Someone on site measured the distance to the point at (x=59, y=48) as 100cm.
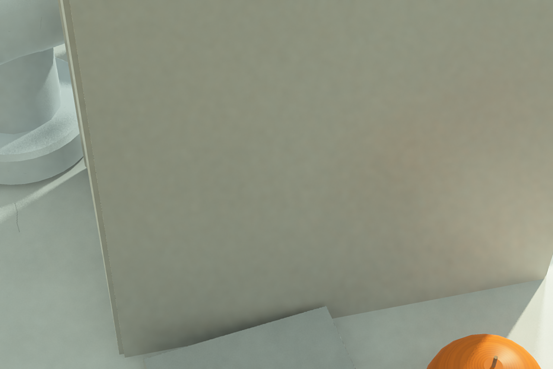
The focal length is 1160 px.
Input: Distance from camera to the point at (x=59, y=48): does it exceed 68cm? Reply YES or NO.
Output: YES.
